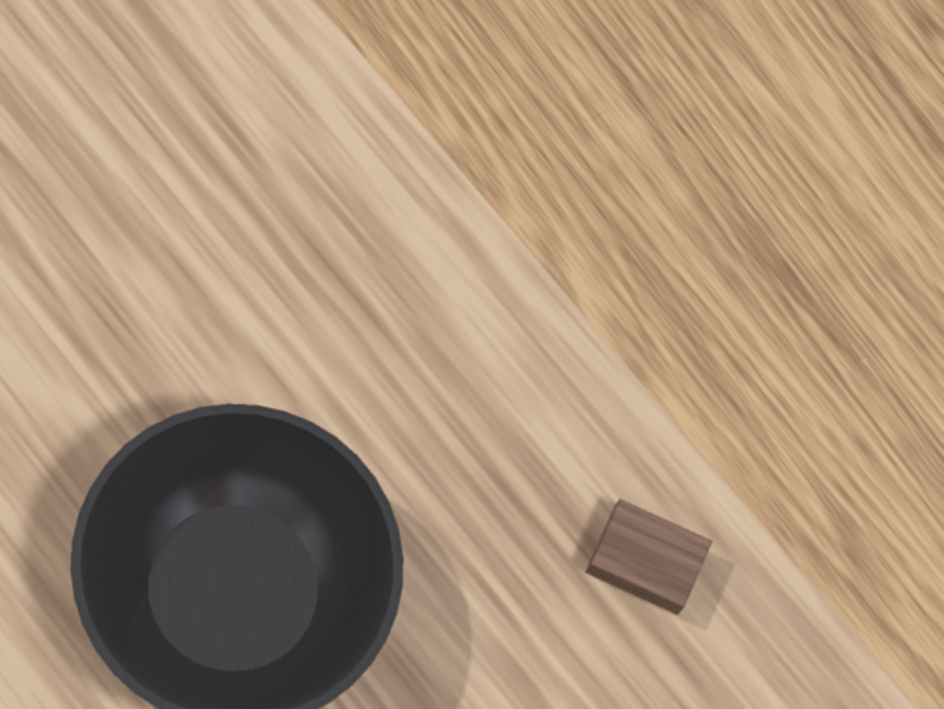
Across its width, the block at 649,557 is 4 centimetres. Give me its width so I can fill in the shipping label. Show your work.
Real size ≈ 4.0 cm, as given
Answer: 4.0 cm
